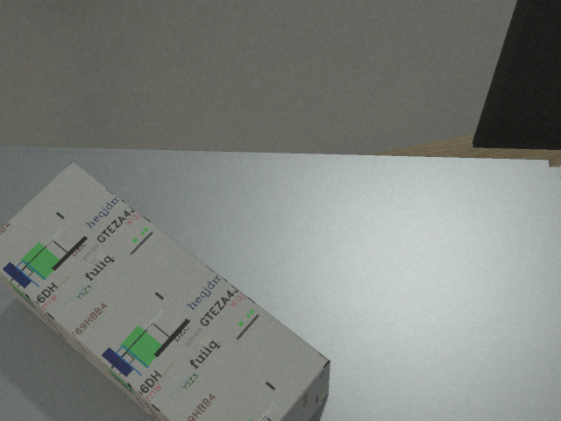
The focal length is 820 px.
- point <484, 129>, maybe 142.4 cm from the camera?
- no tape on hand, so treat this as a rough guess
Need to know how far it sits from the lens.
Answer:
~83.8 cm
